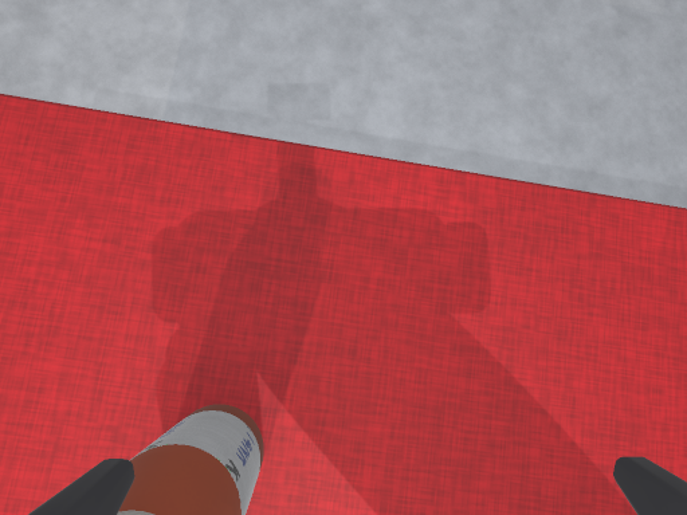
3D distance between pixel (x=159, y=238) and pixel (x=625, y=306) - 23.7 centimetres
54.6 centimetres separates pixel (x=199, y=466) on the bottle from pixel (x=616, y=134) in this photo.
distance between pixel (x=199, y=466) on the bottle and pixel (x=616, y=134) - 54.6 centimetres
